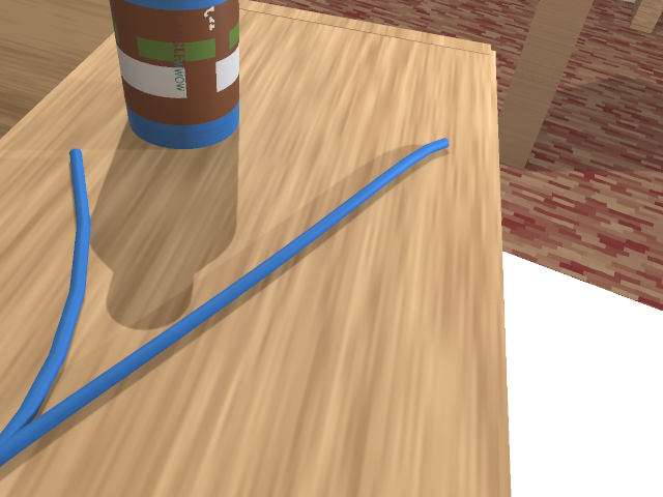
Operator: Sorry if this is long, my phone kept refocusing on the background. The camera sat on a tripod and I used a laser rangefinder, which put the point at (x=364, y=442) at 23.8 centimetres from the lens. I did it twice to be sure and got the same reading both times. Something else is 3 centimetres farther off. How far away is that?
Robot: 26.8 centimetres
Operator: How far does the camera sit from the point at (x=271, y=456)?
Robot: 23 centimetres
